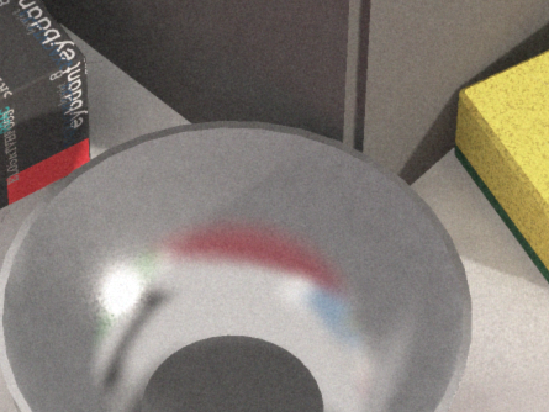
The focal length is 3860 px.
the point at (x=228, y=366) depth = 1.3m
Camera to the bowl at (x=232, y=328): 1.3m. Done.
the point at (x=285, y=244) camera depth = 1.3m
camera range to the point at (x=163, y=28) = 1.3m
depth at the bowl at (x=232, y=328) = 1.3m
